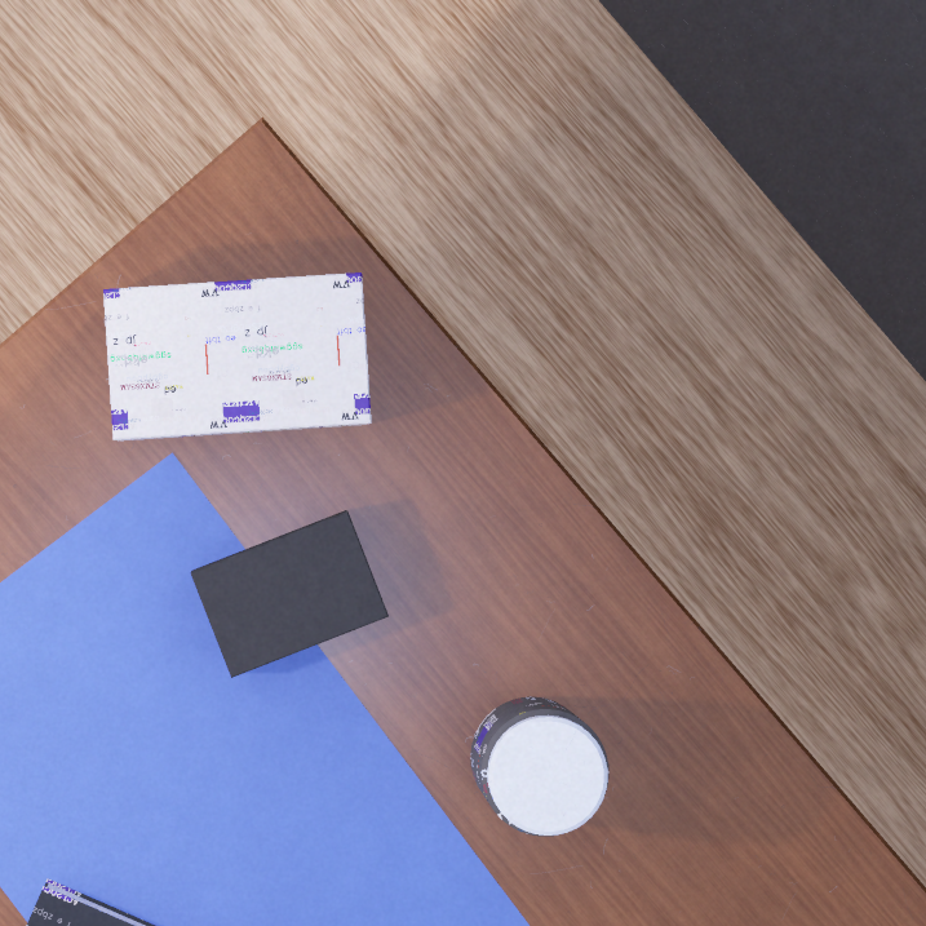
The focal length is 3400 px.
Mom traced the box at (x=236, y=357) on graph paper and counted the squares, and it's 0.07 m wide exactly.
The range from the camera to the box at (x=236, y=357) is 1.58 m.
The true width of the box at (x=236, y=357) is 0.07 m.
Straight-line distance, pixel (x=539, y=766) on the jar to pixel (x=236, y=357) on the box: 0.23 m.
